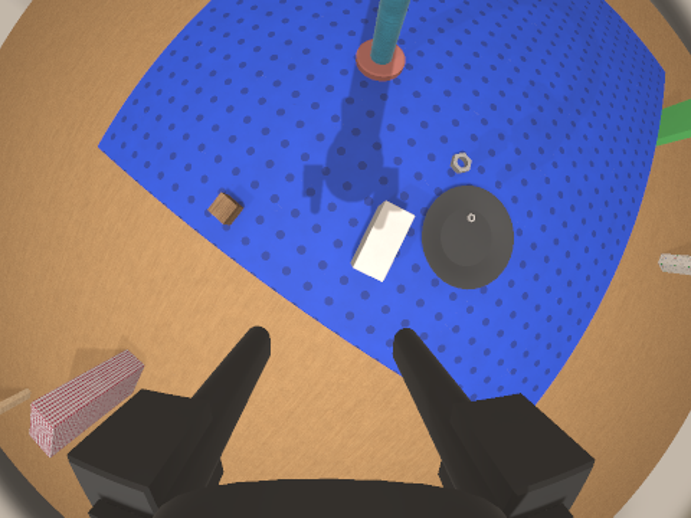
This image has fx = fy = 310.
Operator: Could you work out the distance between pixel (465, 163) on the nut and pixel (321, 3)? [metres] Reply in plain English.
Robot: Pixel (465, 163) on the nut and pixel (321, 3) are 0.439m apart.
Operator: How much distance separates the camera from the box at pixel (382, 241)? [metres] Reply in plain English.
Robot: Along the camera's viewing axis, the box at pixel (382, 241) is 0.422m out.
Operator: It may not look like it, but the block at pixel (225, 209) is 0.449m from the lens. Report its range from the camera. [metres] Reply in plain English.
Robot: The block at pixel (225, 209) has a depth from the camera of 0.449m.
